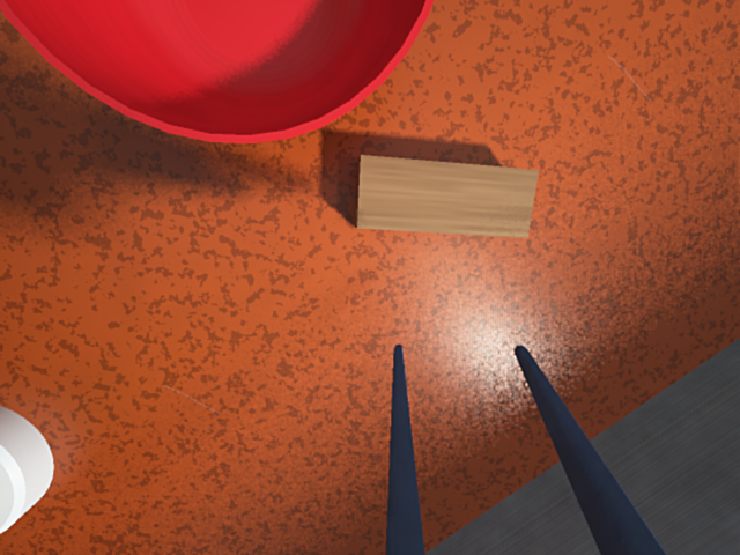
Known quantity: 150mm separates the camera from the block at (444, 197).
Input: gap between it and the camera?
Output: 150mm
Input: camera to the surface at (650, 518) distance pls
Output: About 360mm
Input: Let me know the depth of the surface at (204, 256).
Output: About 168mm
